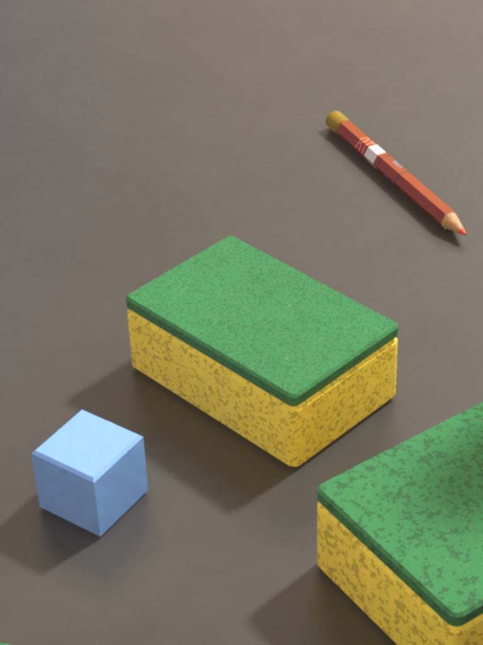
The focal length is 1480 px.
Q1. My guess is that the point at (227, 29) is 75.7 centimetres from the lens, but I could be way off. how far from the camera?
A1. 84.9 centimetres

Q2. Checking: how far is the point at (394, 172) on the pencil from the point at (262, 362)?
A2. 19.1 centimetres

